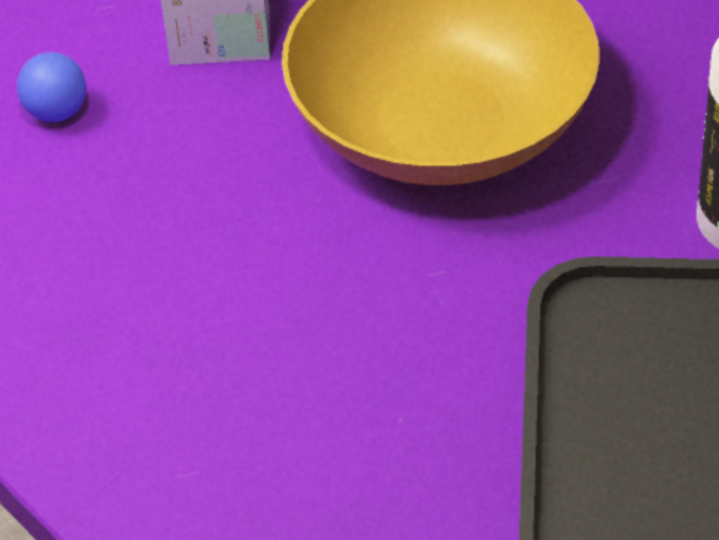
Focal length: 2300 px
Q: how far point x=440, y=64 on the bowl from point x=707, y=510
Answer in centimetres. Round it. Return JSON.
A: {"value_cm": 35}
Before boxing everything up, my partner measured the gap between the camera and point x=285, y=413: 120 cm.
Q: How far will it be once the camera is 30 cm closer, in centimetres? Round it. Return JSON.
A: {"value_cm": 90}
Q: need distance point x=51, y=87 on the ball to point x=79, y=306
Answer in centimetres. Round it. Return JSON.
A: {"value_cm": 14}
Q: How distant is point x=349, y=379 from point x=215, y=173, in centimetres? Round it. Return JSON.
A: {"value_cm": 17}
